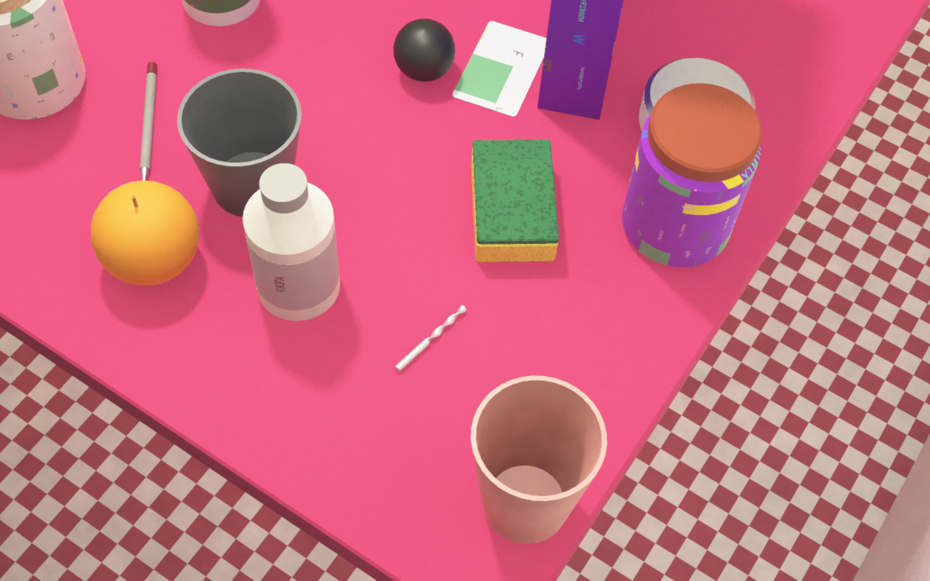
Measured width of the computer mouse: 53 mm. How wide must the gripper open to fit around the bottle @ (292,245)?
57 mm or so.

